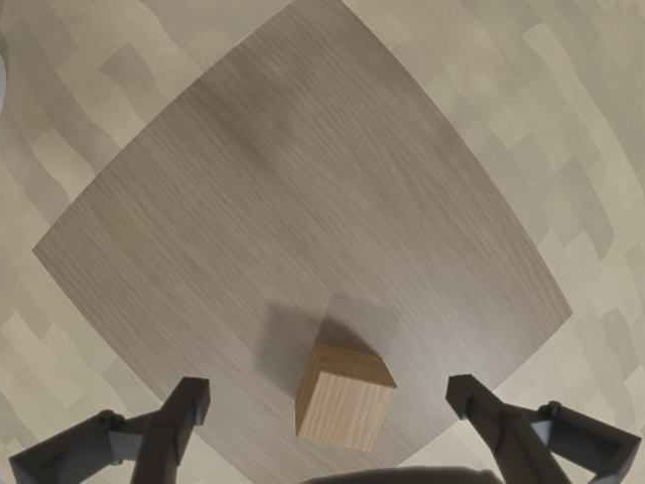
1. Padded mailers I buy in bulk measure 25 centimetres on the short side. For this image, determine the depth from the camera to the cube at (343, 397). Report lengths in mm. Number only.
212
